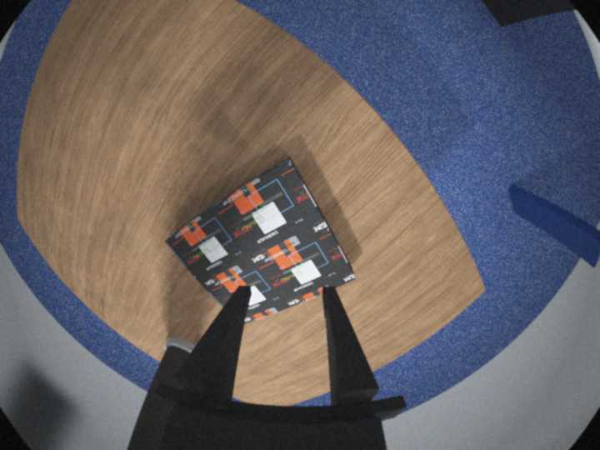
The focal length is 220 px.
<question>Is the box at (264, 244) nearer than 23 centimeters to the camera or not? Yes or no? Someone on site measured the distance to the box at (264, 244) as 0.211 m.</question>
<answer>yes</answer>
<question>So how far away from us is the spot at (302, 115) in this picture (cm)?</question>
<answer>18.6</answer>
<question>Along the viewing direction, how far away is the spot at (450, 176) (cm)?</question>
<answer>84.8</answer>
